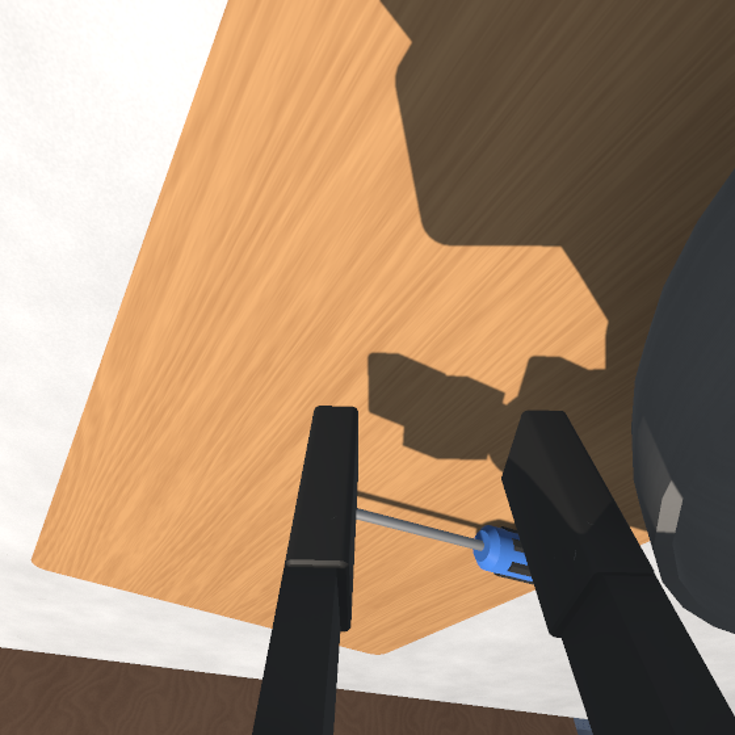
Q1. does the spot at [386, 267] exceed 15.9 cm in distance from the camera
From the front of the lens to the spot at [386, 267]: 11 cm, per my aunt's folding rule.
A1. no

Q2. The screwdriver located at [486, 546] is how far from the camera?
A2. 18 cm

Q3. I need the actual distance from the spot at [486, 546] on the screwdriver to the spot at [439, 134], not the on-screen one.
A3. 16.5 cm

